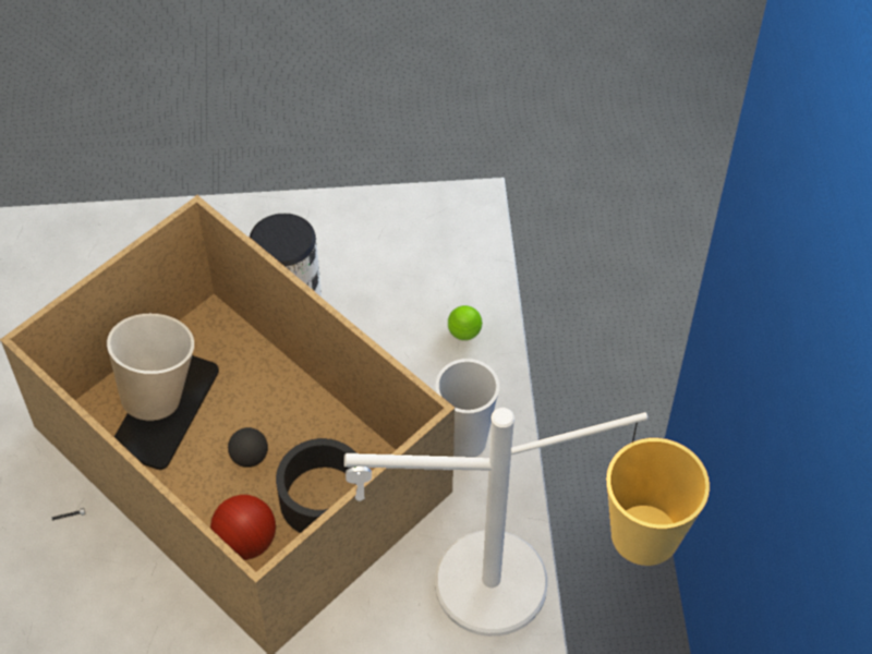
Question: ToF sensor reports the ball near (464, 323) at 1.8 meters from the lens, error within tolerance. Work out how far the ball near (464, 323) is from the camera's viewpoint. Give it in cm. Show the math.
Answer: Depth ~ 180.0 cm (as stated)
There's nothing to calculate: the depth is 180.0 cm.
